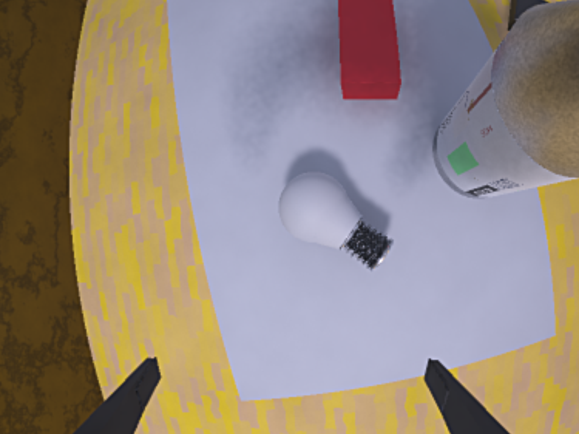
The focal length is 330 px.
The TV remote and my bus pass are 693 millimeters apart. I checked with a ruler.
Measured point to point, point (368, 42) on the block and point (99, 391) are 718 millimeters apart.
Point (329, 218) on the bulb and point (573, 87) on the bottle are 147 millimeters apart.
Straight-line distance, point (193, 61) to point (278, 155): 121 millimeters.
